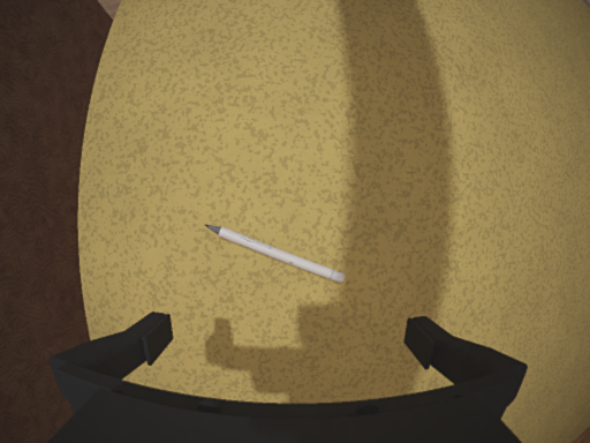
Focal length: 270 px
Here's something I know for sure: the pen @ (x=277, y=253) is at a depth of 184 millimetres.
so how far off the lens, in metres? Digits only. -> 0.184
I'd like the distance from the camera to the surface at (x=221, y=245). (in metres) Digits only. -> 0.188
